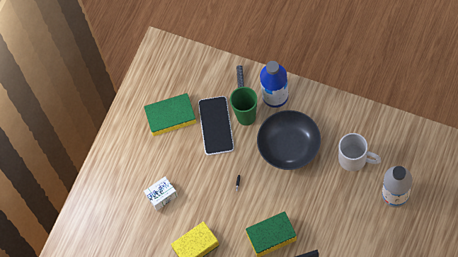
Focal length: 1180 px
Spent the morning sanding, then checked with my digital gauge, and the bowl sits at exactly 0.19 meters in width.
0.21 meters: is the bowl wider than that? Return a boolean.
False

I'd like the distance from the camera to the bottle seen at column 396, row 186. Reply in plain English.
3.36 meters.

